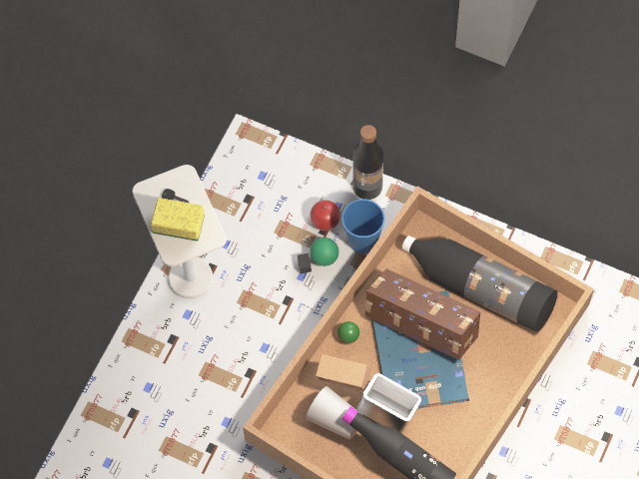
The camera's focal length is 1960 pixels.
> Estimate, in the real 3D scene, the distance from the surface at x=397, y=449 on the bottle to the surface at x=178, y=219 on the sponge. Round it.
about 2 feet
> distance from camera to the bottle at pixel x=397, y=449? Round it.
about 12 feet
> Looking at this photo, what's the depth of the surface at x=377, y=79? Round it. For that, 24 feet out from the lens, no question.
24 feet
